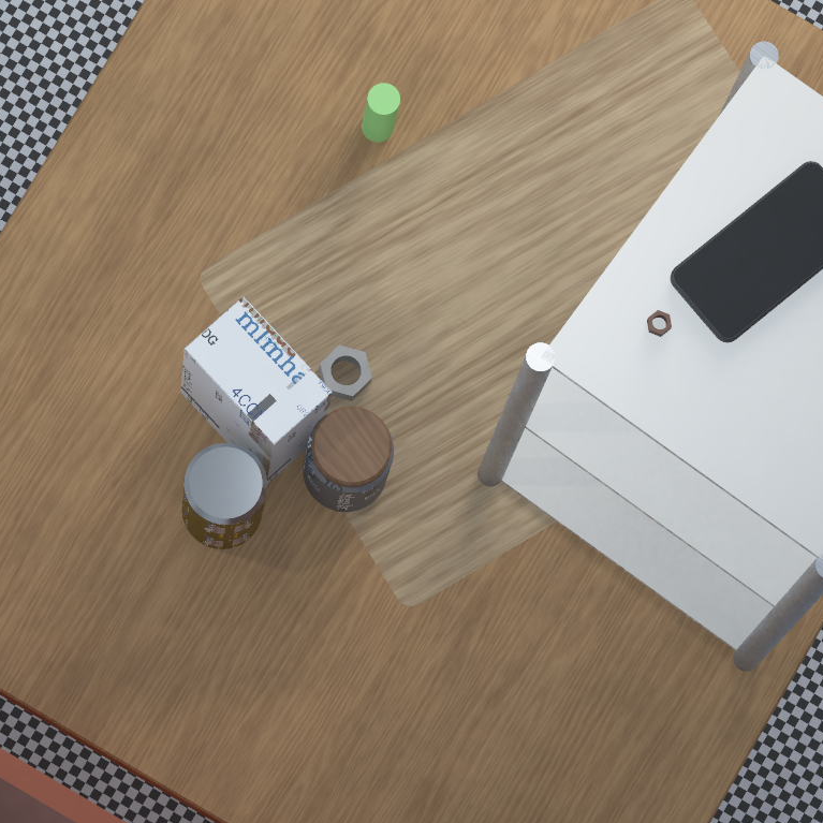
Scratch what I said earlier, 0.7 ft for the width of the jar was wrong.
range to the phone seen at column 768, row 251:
11.2 ft
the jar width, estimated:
0.2 ft
